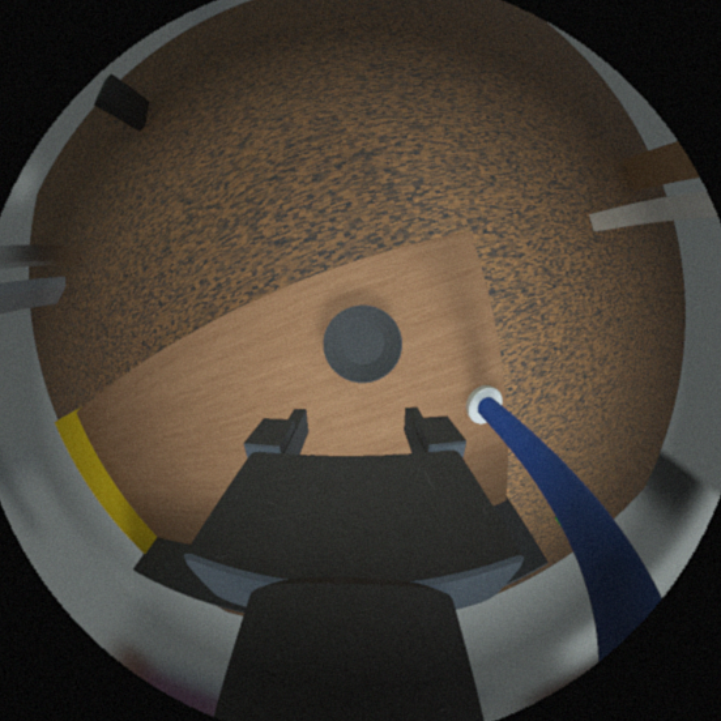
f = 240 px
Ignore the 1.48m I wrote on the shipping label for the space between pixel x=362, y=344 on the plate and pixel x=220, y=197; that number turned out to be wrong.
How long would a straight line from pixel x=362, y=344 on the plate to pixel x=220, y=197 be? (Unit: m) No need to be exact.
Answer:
1.17m
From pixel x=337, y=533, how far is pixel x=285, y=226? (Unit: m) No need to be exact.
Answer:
1.17m
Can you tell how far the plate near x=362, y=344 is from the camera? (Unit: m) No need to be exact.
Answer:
0.47m
